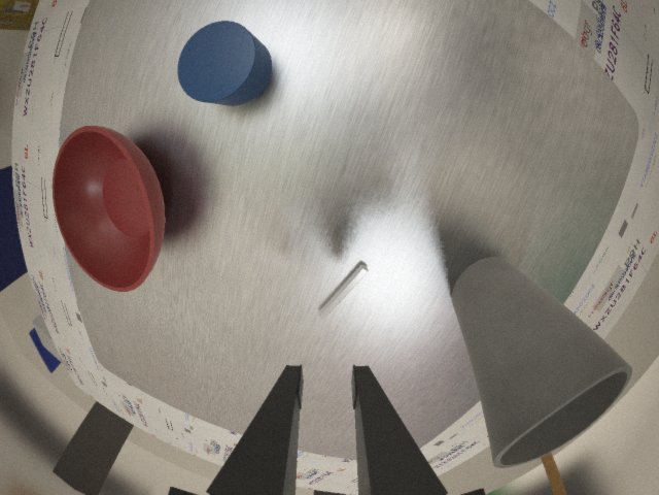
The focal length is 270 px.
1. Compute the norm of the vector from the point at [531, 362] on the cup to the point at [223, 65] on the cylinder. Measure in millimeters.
166 mm
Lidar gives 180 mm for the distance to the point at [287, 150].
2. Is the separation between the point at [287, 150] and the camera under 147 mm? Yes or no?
no
